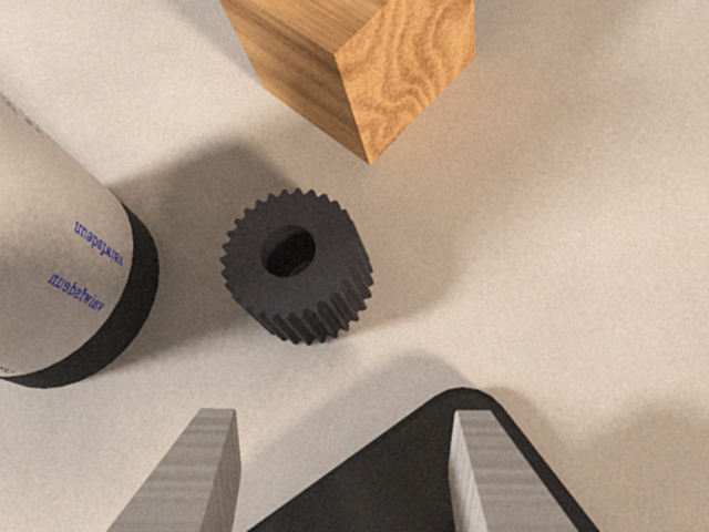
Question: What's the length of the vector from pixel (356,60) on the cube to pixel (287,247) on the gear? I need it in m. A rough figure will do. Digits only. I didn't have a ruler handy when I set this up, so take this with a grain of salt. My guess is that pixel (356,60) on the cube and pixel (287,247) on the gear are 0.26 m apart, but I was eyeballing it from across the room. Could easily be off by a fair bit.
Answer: 0.05

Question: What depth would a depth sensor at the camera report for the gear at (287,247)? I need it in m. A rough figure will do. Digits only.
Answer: 0.16

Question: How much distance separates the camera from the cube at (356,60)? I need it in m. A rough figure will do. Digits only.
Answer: 0.15

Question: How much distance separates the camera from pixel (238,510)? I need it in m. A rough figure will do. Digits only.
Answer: 0.15

